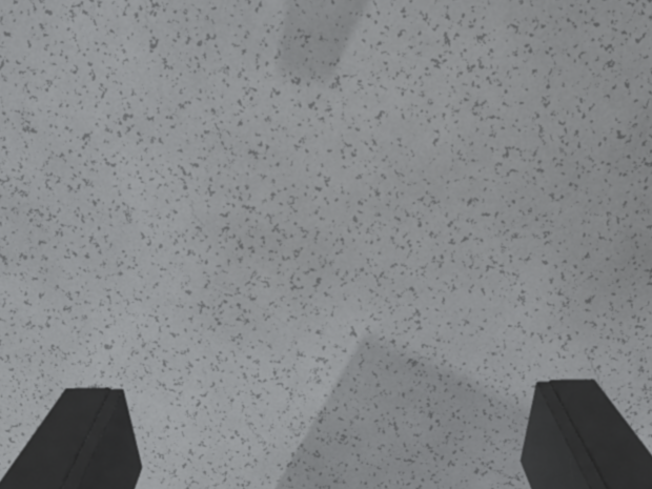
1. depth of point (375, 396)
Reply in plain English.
Maybe 13.4 centimetres.
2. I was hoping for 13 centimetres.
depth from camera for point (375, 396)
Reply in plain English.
13.4 centimetres, roughly.
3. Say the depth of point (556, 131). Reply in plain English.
Point (556, 131) sits about 11.6 centimetres away.
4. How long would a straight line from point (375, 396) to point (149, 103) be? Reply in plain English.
My estimate is 8.6 centimetres.
